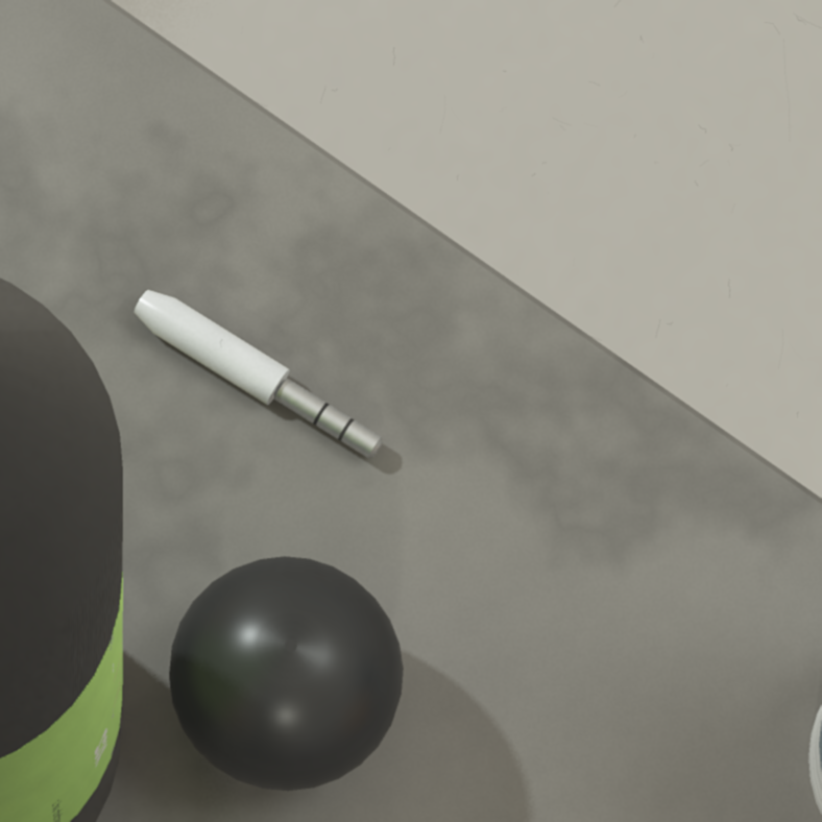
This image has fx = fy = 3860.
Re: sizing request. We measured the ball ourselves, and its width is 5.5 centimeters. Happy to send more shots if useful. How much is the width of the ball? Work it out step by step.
True size = 5.5 cm (from the question)
So the width is 5.5 cm.
